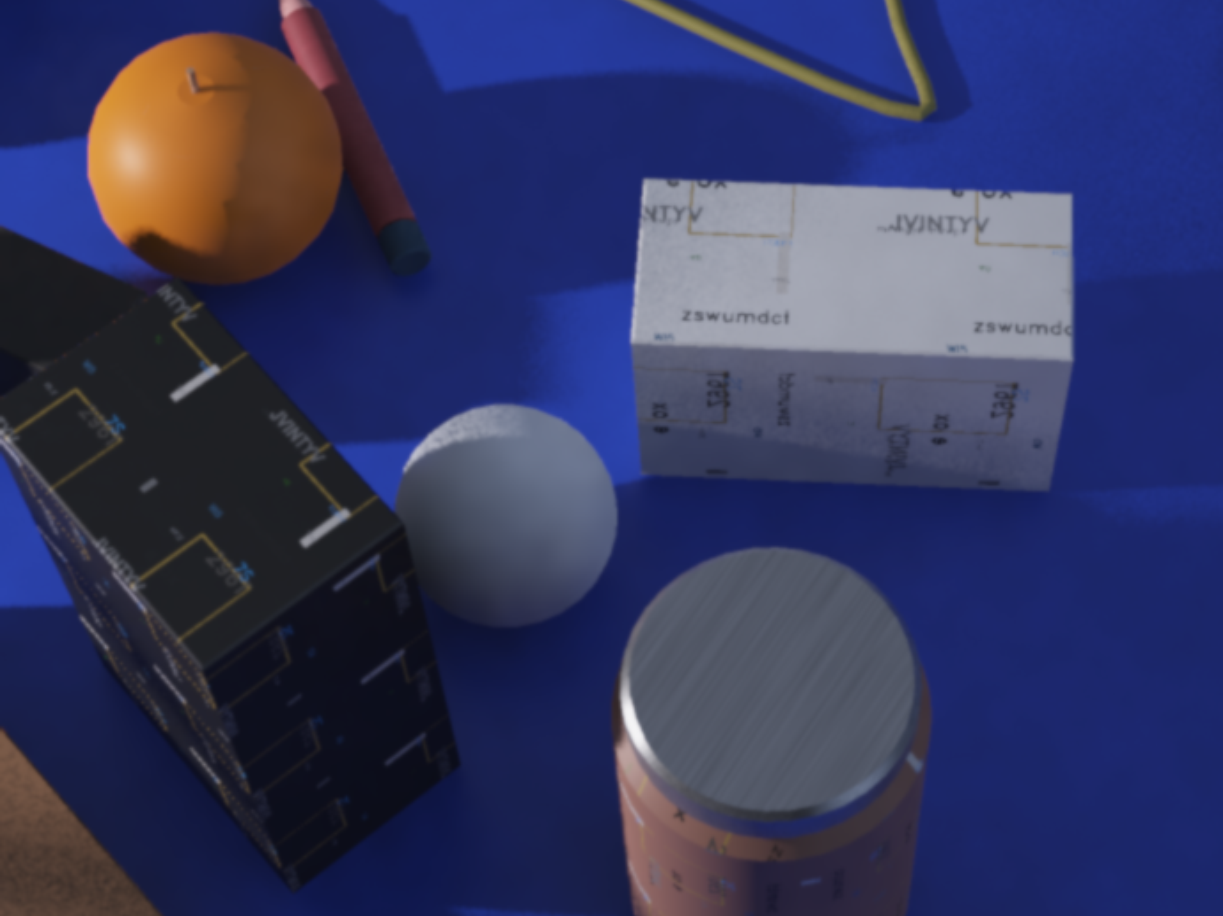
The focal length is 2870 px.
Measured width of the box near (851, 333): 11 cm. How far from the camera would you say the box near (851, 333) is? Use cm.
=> 72.3 cm
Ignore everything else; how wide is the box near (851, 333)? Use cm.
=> 11 cm
